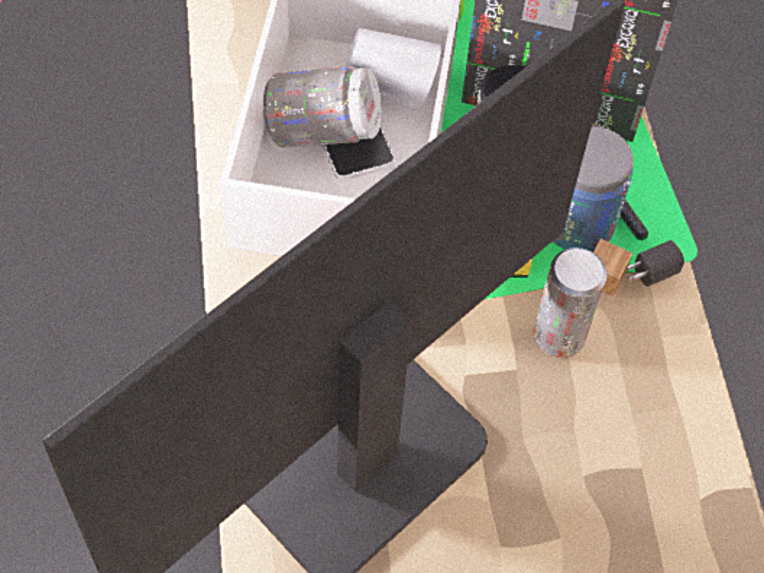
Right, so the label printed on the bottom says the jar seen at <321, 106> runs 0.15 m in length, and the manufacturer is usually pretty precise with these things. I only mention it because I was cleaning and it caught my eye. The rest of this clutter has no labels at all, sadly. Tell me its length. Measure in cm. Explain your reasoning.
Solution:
Physical size = 15.0 cm (from the question)
Answer: 15.0 cm
